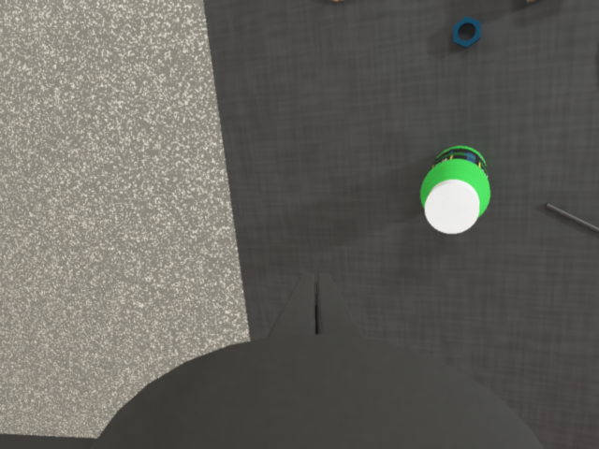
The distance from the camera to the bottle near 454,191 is 0.248m.
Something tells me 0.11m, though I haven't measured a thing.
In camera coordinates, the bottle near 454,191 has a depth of 0.248m.
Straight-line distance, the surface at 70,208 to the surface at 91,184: 0.153m.
